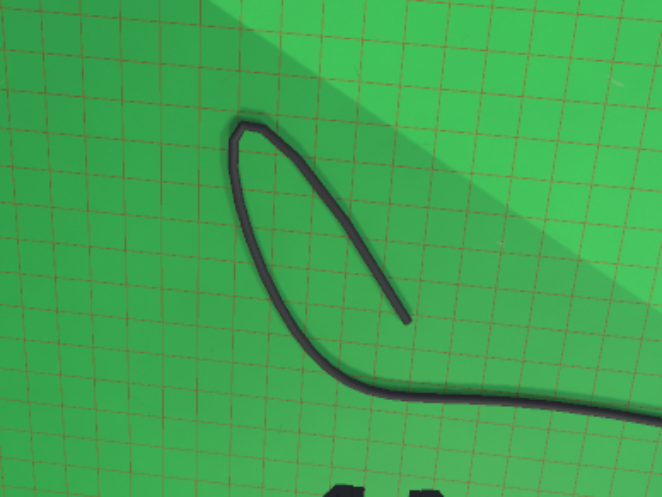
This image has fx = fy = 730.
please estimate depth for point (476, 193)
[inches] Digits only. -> 9.3
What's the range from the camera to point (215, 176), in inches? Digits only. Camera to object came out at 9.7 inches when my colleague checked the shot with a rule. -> 9.7
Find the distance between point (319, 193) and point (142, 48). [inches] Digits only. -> 2.9
